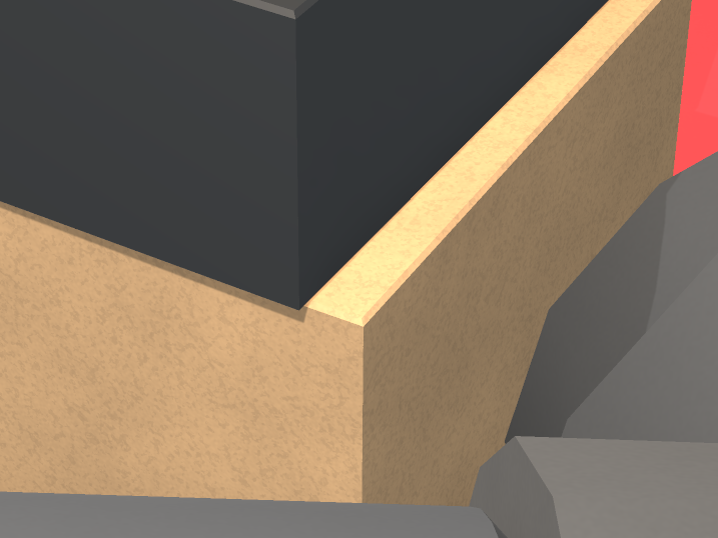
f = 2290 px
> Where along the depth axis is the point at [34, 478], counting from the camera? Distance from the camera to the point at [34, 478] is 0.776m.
0.776m.
